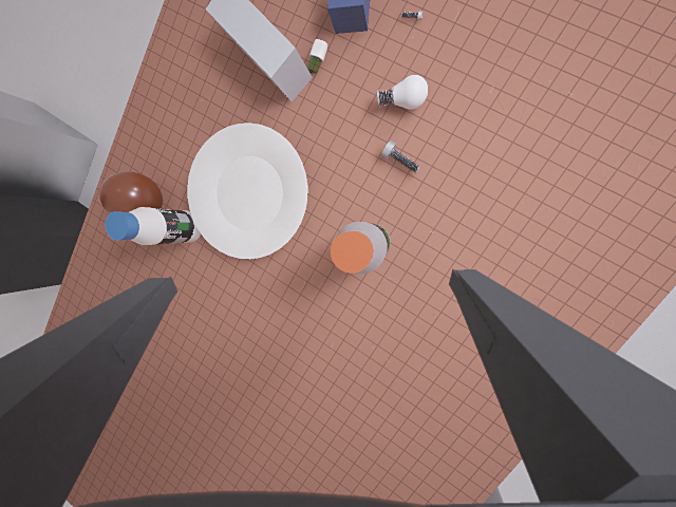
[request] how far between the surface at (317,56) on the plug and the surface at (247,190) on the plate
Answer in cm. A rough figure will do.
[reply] It's about 18cm.
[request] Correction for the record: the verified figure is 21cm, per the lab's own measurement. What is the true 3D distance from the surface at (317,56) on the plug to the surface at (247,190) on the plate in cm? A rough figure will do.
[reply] 21cm
